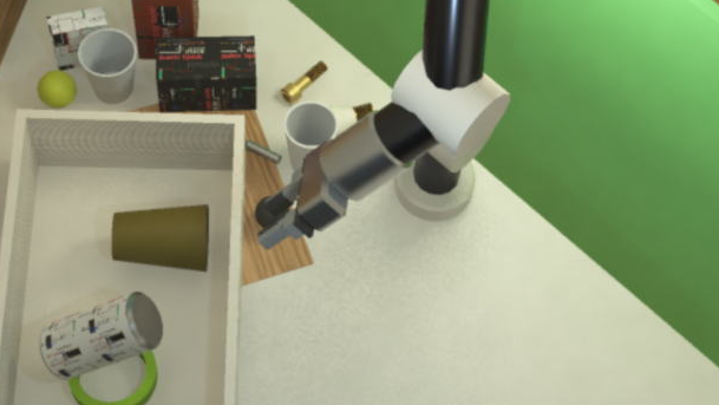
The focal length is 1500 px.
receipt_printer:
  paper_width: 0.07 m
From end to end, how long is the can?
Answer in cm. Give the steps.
Depth: about 164.2 cm
Edges: (41, 357), (159, 315)
Apparent size = sqrt((159 - 41)^2 + (357 - 315)^2) = 125 px
Actual size = depth * apparent size / focal length = 164.2 * 125 / 1500 = 13.7 cm
